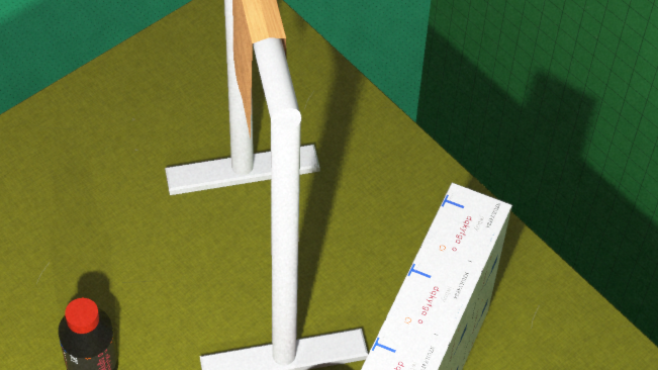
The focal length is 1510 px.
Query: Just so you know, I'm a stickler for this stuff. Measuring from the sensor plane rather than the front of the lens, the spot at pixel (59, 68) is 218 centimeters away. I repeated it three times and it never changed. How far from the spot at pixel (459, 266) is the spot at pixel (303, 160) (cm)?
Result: 27.6
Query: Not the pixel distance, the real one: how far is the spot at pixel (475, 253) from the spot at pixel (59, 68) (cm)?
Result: 118.8
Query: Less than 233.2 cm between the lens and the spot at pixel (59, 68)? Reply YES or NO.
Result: YES
